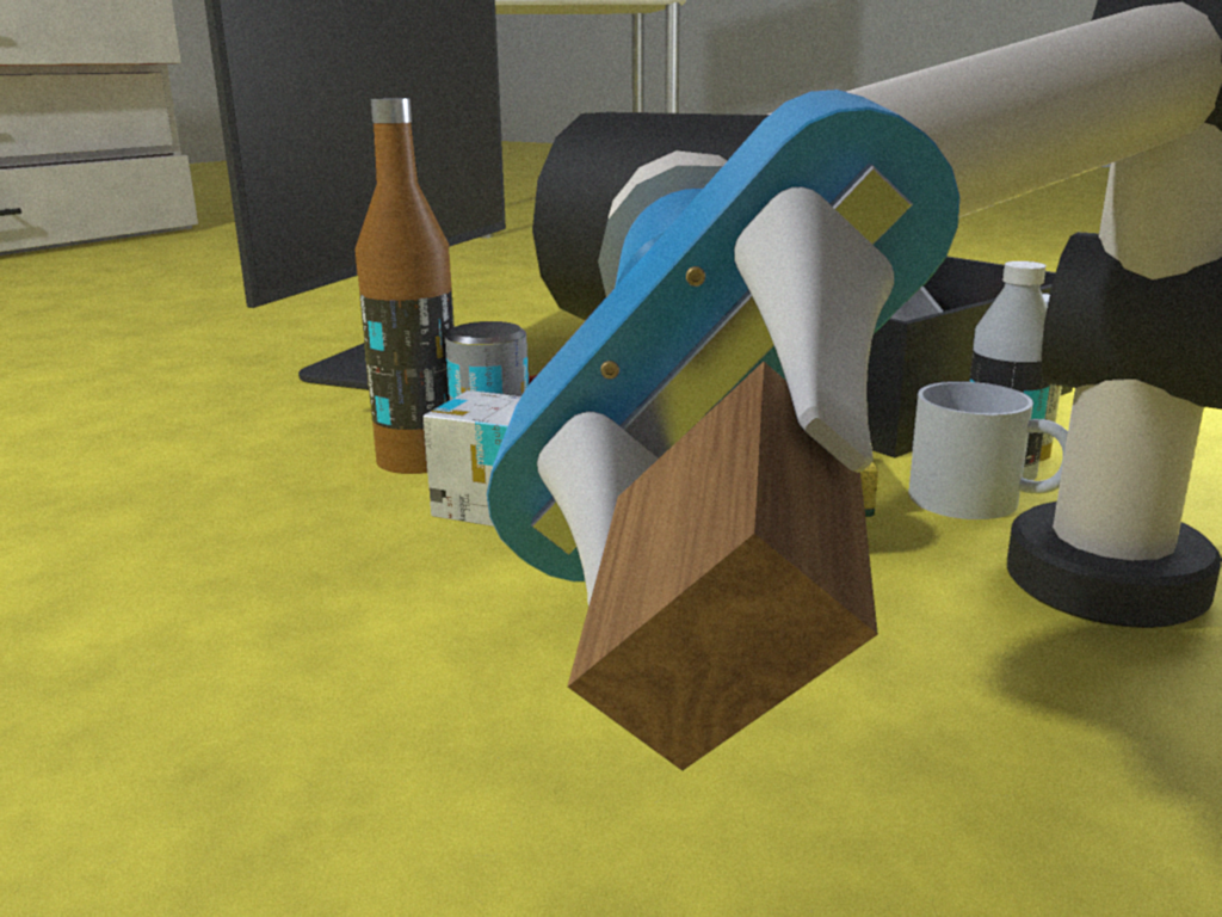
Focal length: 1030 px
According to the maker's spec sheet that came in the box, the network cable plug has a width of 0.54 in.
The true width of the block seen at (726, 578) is 2.4 in.
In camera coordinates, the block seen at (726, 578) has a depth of 6 in.
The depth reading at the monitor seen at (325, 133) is 39.7 in.
